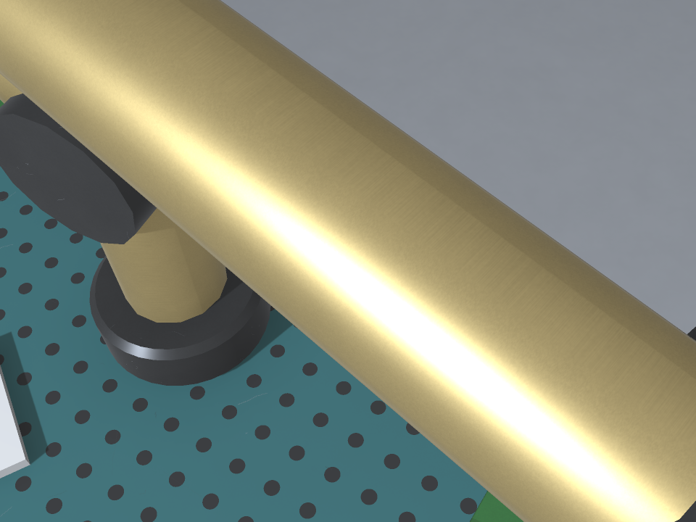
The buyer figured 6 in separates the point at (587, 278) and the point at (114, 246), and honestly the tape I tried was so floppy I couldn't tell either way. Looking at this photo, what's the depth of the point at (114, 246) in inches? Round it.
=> Around 16 in.
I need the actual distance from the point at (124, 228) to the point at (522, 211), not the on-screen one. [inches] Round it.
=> Roughly 45 in in a straight line.
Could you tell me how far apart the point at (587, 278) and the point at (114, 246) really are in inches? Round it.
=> ~10 in
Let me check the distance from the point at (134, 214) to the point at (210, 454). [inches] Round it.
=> Estimated: 6 in.
